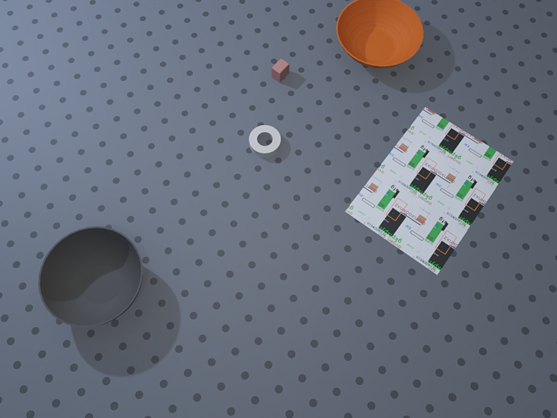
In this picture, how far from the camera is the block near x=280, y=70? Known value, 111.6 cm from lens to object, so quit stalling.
111.6 cm
